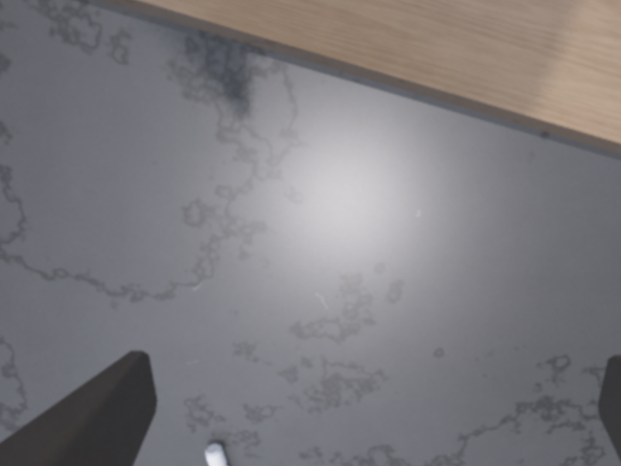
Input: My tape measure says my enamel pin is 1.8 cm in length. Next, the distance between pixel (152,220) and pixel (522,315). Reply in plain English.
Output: I'd say 15 cm.
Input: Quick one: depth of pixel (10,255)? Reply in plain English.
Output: Estimated at 22 cm.
